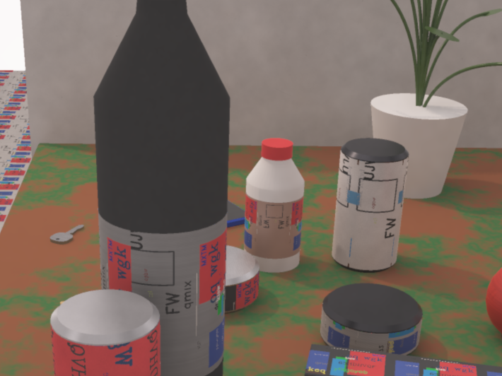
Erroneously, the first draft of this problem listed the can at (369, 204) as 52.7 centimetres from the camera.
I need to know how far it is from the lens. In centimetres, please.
~84.7 centimetres
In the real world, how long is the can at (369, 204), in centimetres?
~13.2 centimetres
